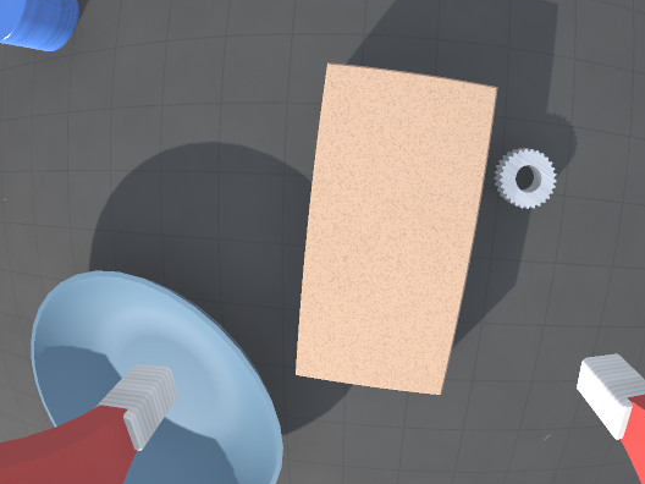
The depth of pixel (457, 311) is 184 mm.
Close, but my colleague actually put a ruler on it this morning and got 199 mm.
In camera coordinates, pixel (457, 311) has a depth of 199 mm.
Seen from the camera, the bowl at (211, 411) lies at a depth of 274 mm.
